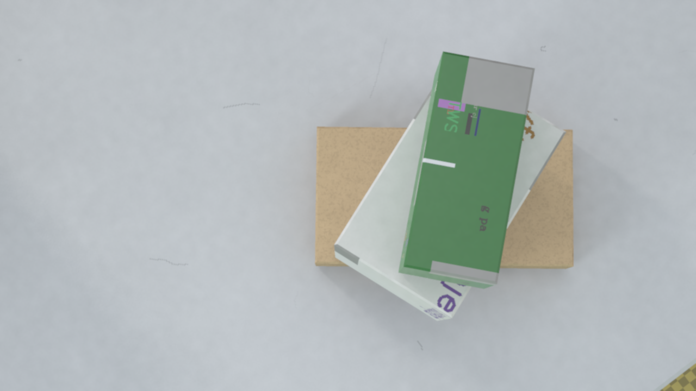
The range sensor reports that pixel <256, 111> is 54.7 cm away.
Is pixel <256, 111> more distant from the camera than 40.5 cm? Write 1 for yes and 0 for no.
1
